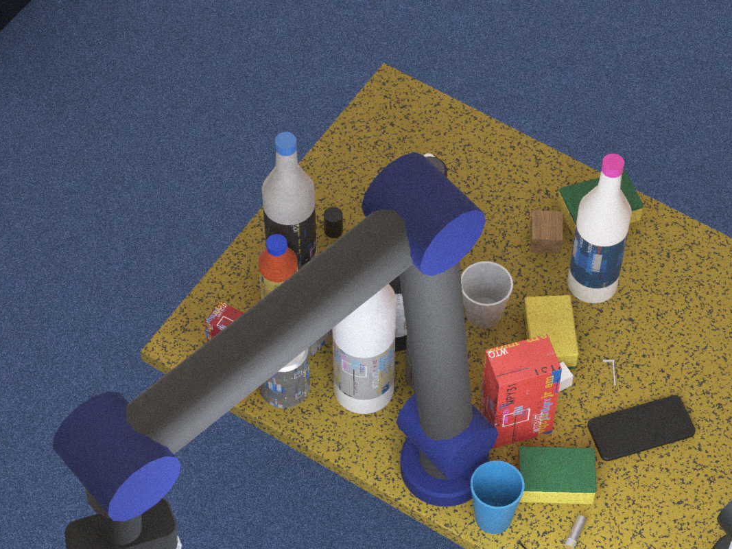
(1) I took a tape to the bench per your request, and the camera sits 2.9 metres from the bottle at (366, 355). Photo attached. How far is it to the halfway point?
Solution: 1.45 metres
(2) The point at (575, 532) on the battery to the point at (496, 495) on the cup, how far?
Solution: 0.13 metres
